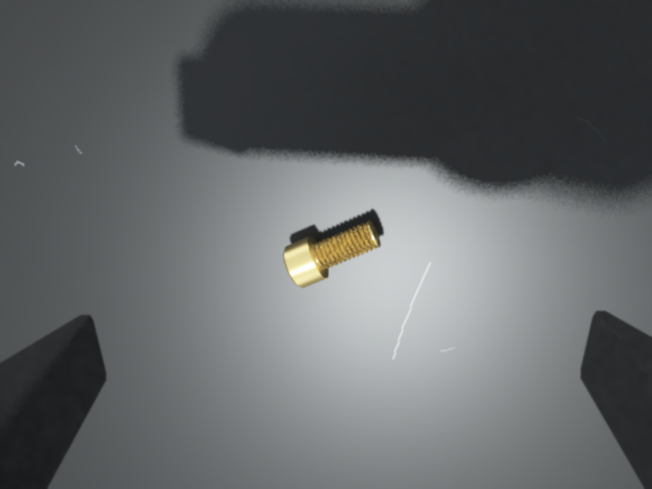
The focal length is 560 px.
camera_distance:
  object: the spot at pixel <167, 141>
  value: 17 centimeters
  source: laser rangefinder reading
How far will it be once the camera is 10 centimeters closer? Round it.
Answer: 7 centimeters
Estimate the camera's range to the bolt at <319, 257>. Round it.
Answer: Approx. 16 centimeters
